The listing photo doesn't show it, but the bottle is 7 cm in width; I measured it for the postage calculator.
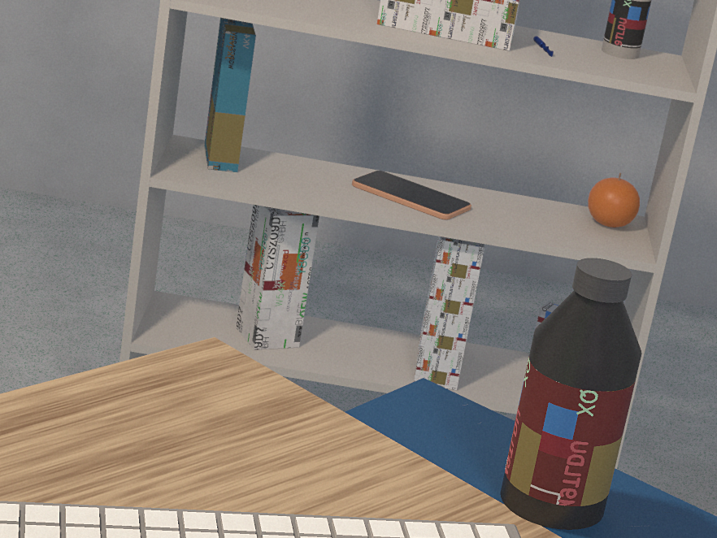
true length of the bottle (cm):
18
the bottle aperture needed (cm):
7
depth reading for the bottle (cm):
114
